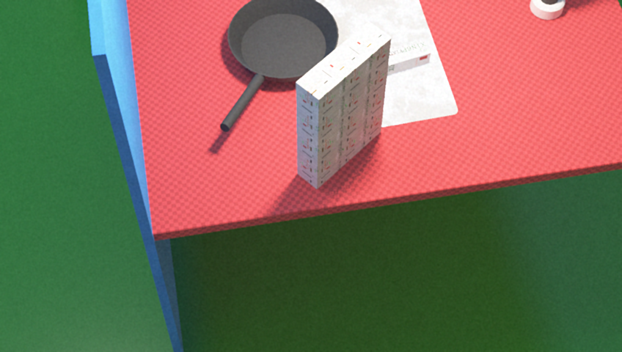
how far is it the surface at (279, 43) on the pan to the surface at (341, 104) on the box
about 0.41 meters
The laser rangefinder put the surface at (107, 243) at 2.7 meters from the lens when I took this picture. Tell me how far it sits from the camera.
2.7 meters
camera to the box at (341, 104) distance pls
about 1.9 meters
